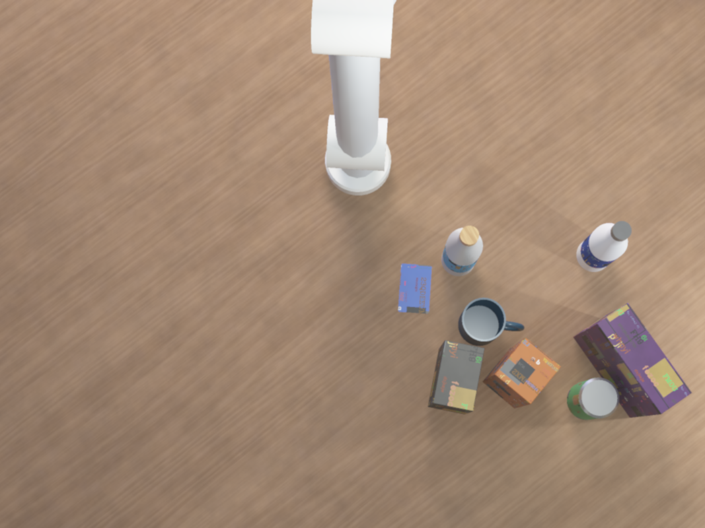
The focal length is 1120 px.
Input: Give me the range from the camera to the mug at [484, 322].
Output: 6.4 feet
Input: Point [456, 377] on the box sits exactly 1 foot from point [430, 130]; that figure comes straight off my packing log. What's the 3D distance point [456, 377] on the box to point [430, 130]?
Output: 1 foot
